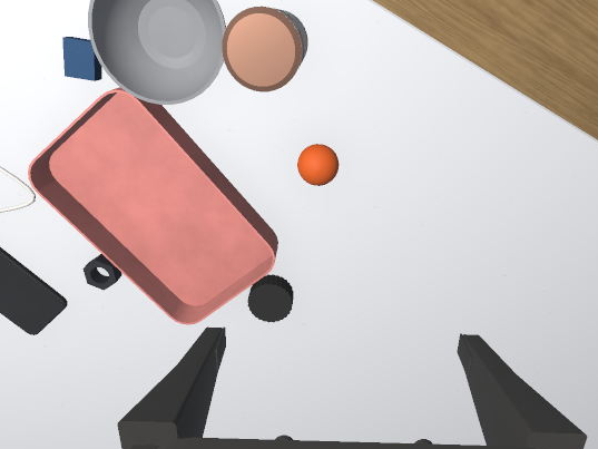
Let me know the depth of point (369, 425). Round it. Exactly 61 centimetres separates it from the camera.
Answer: 61 centimetres
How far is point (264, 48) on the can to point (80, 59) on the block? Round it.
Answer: approx. 21 centimetres
